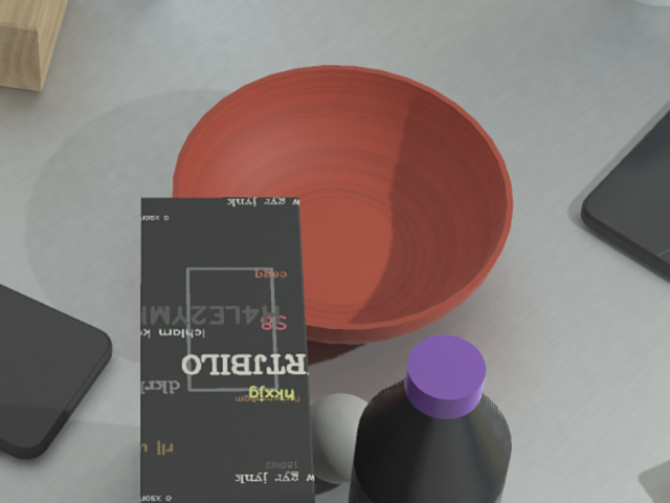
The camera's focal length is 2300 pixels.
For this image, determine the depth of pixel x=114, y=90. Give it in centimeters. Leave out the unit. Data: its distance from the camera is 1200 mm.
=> 120
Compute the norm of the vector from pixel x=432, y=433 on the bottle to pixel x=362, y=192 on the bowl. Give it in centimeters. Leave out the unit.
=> 27.7
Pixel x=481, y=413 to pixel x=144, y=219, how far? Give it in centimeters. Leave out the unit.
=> 15.5
